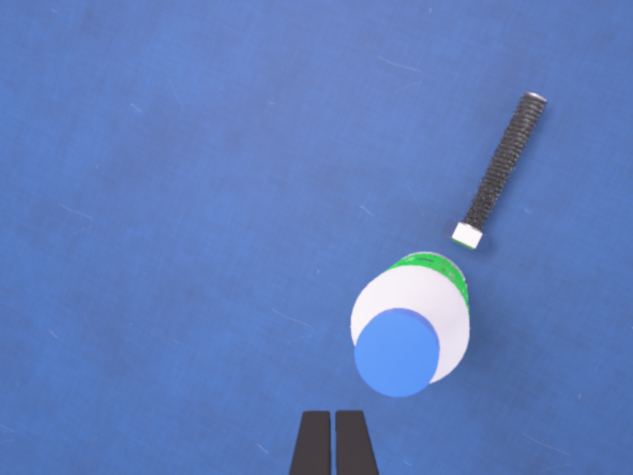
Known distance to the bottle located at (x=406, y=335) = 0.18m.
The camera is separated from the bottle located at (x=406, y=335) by 0.18m.
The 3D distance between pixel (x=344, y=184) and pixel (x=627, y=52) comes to 0.17m.
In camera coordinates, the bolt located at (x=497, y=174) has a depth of 0.3m.
